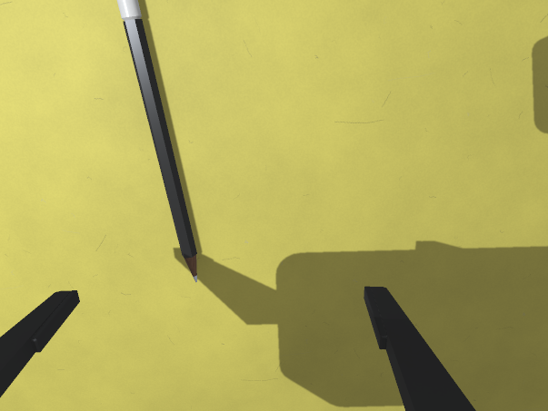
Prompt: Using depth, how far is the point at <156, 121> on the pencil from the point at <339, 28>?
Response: 8.3 centimeters

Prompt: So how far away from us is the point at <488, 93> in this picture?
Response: 17.3 centimeters

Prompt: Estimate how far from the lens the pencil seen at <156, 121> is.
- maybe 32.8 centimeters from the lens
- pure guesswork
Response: 16.8 centimeters

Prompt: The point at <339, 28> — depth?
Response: 16.2 centimeters

